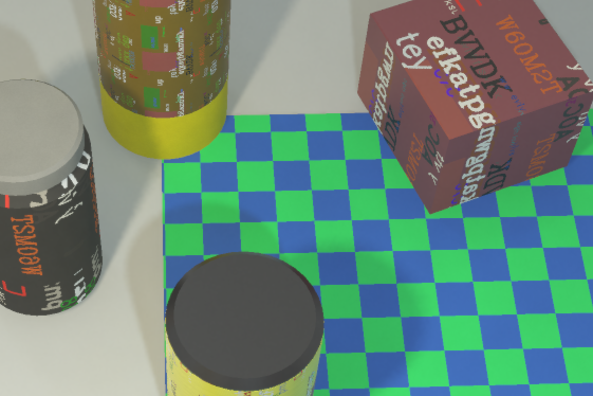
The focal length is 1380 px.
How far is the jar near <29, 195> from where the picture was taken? 66 centimeters
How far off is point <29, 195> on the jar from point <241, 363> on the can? 14 centimeters
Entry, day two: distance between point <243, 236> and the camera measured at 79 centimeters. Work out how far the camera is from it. 79 centimeters
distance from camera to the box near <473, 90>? 77 centimeters
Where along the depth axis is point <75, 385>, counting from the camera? 73 centimeters
